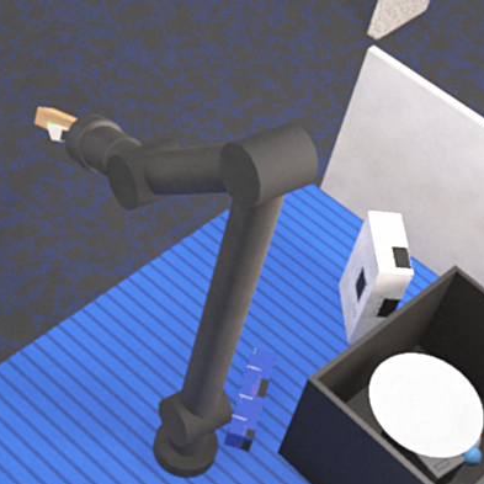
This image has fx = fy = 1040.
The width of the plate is 0.6 feet.
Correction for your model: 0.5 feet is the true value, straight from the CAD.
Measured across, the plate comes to 0.5 feet.
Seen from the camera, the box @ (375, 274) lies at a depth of 4.8 feet.
